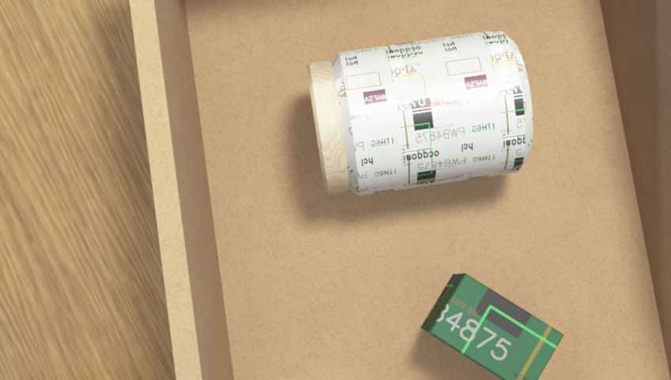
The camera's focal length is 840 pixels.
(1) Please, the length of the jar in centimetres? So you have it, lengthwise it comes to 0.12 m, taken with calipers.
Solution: 12 cm
